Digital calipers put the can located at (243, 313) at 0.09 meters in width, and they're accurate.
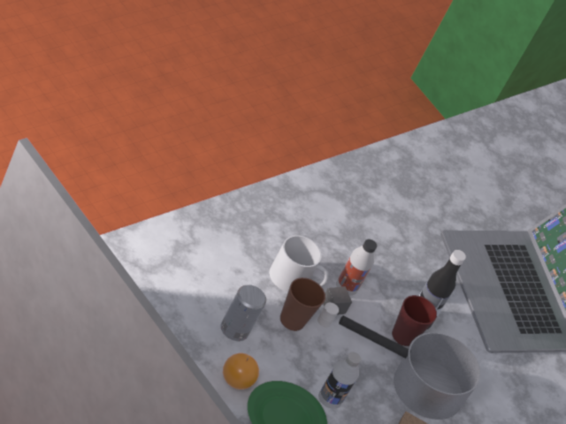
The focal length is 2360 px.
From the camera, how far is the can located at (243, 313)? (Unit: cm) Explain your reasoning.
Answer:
Physical size ≈ 9.0 cm (from the question)
Edge pixels: (230, 306), (257, 320)
Apparent size = √((257 − 230)² + (320 − 306)²) = 30 px
Depth = focal length × physical size ÷ apparent size = 2360 × 9.0 ÷ 30 = 708.0 cm
